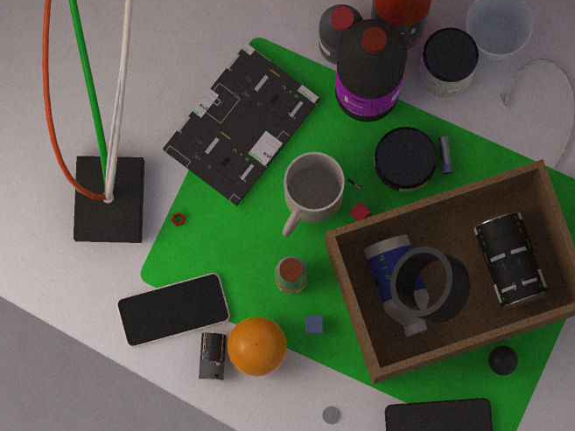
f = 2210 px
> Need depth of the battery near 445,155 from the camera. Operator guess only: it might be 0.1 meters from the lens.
Somewhere near 2.98 meters.
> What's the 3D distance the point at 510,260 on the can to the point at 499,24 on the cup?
approx 0.34 meters
